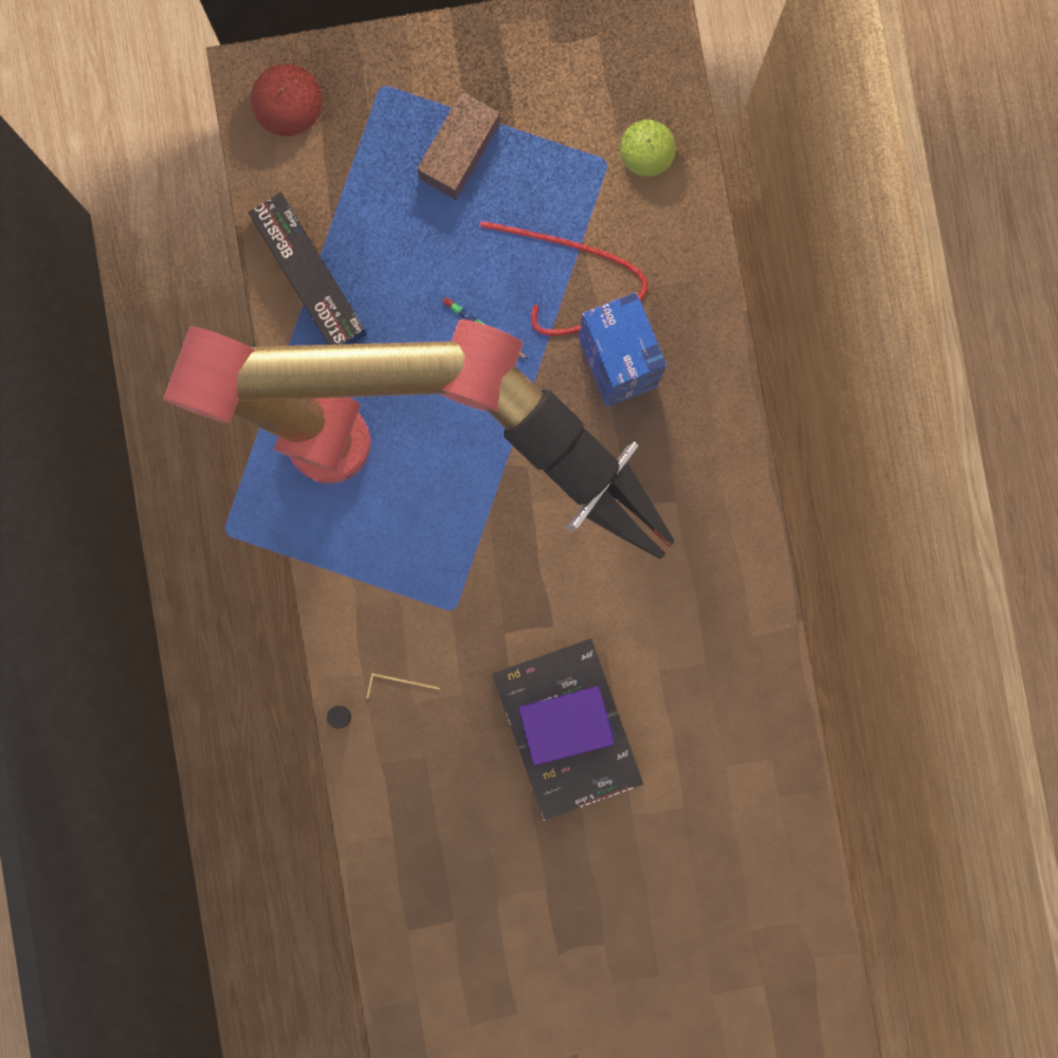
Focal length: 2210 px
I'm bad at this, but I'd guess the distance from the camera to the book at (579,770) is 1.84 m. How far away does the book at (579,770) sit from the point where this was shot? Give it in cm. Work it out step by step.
Actual span ≈ 12.2 cm
Endpoints: (517, 747), (617, 711)
Span in pixels = √((617 − 517)² + (747 − 711)²) = 106 px
Distance = focal length × actual span ÷ span in pixels = 2210 × 12.2 ÷ 106 = 254.4 cm
